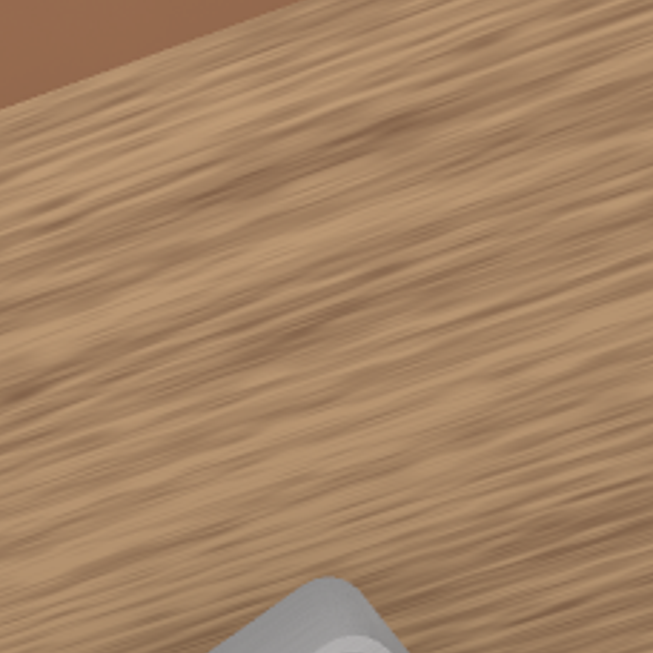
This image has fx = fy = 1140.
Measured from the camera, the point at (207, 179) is 25 cm away.
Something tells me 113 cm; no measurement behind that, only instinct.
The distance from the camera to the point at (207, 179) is 25 cm.
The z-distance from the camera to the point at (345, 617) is 25 cm.
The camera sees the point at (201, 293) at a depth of 25 cm.
